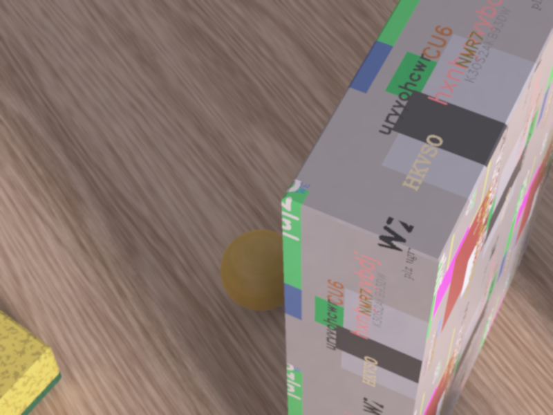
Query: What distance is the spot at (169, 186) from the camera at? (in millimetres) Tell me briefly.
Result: I'd estimate 716 mm.
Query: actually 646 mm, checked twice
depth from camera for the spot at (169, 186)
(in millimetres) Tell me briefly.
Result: The depth is 646 mm.
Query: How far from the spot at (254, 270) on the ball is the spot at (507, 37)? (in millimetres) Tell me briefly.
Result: Straight line: 228 mm.
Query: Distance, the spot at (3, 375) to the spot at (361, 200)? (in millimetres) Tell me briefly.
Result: Straight line: 266 mm.
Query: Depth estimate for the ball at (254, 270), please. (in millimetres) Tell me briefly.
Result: 576 mm.
